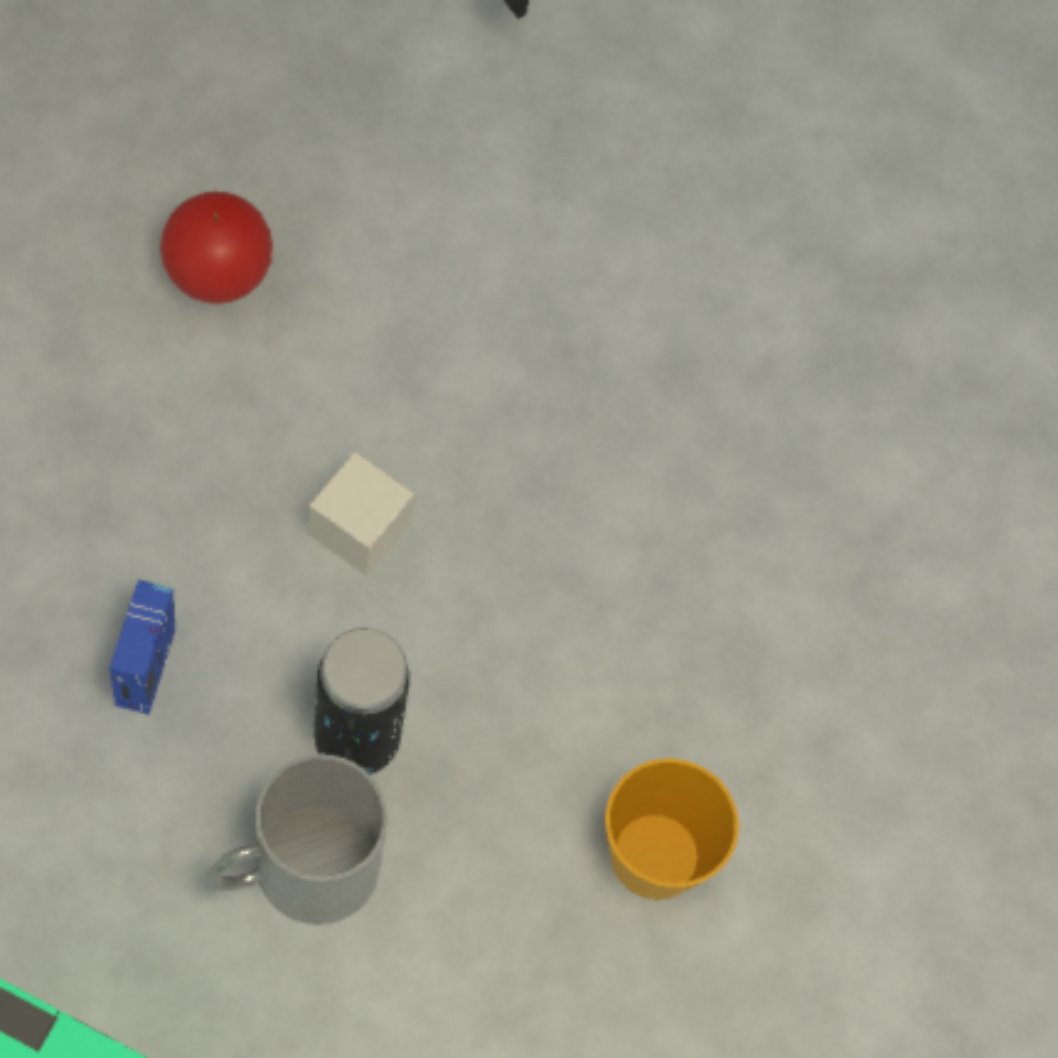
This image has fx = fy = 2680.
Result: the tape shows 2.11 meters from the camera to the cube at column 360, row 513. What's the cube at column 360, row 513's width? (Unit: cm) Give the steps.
Distance = 211.0 cm (your figure)
Edges: (326, 487), (394, 539)
Size in pixels = √((394 − 326)² + (539 − 487)²) = 86 px
Real size = distance × size in pixels ÷ focal length = 211.0 × 86 ÷ 2680 = 6.8 cm
